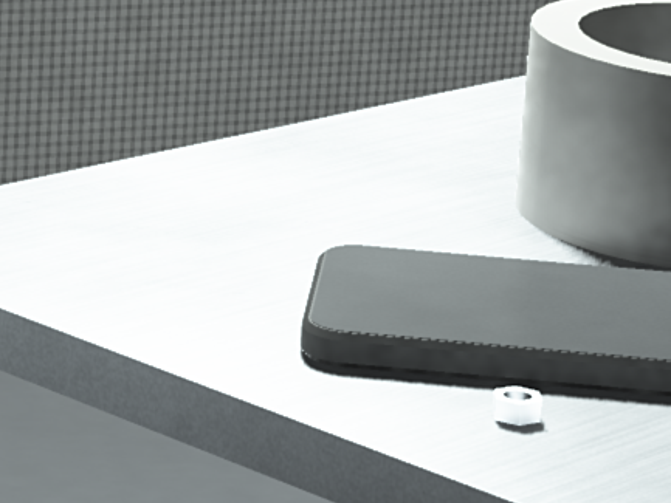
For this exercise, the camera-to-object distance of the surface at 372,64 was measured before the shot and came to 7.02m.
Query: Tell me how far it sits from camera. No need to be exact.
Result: 7.02m
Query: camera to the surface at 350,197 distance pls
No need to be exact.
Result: approx. 1.2m
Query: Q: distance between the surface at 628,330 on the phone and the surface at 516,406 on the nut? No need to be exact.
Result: approx. 0.07m
